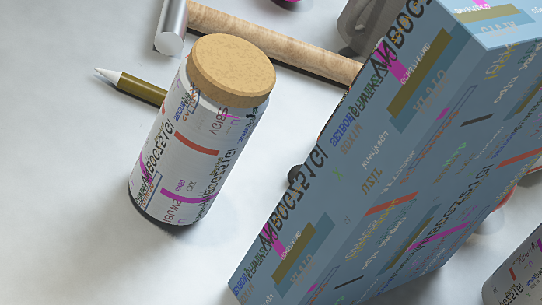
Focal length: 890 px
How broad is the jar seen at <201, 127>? That'd be about 0.063 meters.
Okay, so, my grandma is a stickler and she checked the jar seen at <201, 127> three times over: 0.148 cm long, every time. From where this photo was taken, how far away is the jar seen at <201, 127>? Approximately 0.596 meters.
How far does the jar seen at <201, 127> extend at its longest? About 0.148 meters, going by the photo. Is 0.148 cm a typo?
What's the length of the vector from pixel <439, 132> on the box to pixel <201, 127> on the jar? 0.166 meters or so.
